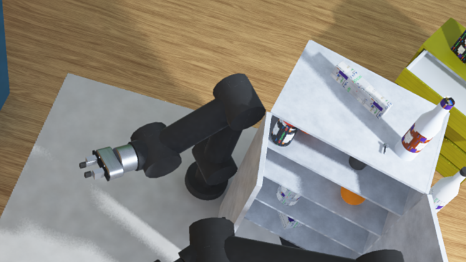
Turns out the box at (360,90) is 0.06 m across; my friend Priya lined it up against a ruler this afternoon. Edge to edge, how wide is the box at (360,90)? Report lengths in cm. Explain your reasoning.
True size = 6.0 cm (given)
No estimate is needed, so the answer is 6.0 cm.
